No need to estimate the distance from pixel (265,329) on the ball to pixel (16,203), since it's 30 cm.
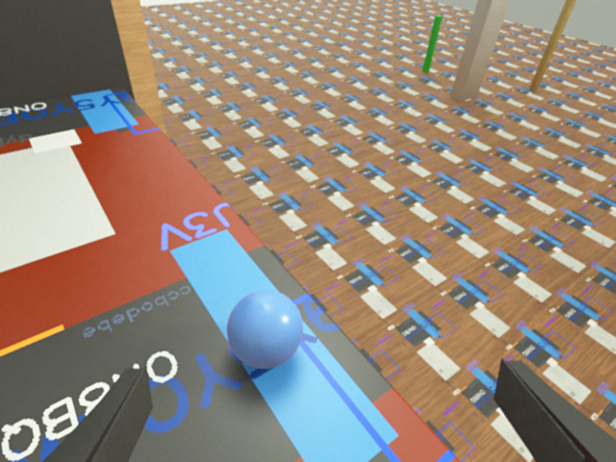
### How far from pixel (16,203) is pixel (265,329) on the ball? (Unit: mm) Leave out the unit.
300

